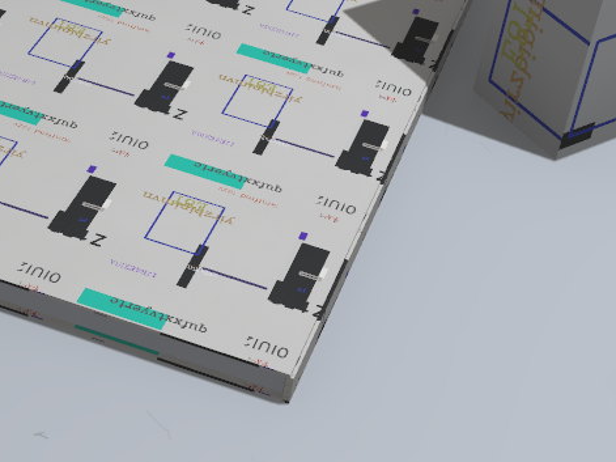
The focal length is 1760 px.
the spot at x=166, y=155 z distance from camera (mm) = 506
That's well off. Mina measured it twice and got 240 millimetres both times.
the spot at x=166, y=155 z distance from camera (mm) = 240
